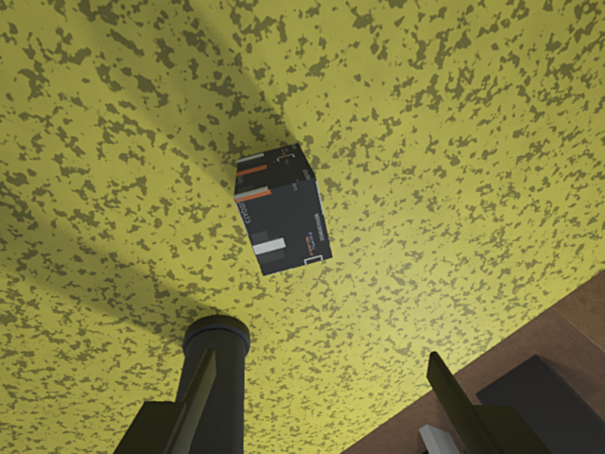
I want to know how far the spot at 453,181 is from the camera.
About 0.356m.
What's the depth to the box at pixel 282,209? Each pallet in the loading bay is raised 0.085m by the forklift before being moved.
About 0.233m.
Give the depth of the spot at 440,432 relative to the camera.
About 2.321m.
